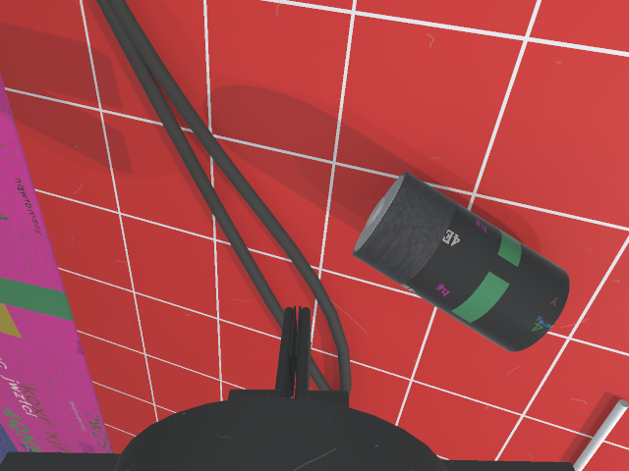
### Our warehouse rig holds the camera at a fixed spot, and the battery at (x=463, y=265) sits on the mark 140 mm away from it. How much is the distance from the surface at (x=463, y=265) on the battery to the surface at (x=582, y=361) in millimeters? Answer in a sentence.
In the real scene, the surface at (x=463, y=265) on the battery and the surface at (x=582, y=361) are separated by 86 mm, point to point.

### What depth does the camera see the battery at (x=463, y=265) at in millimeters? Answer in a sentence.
In camera coordinates, the battery at (x=463, y=265) has a depth of 140 mm.

